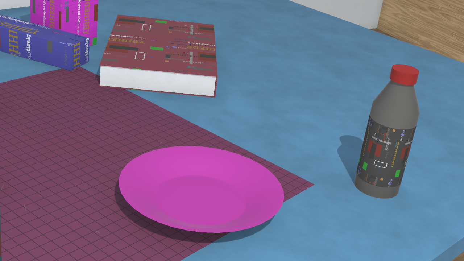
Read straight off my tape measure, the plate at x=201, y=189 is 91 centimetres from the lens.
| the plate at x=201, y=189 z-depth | 91 centimetres |
